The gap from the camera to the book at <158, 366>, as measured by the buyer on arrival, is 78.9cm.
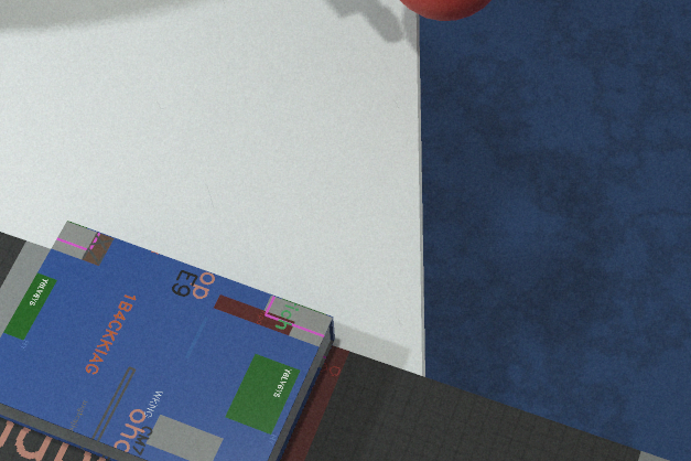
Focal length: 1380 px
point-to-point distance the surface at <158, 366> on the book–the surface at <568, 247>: 102.9cm
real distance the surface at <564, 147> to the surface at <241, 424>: 111.8cm
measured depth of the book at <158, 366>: 78.9cm
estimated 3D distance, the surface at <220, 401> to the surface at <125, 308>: 8.3cm
